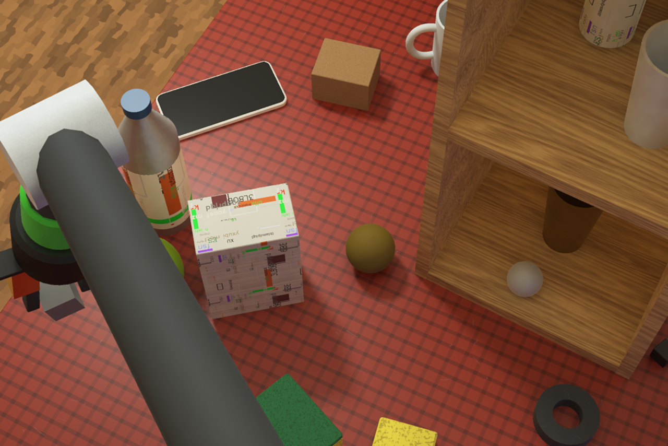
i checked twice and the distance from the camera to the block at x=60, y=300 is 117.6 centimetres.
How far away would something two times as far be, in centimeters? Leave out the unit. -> 235.2
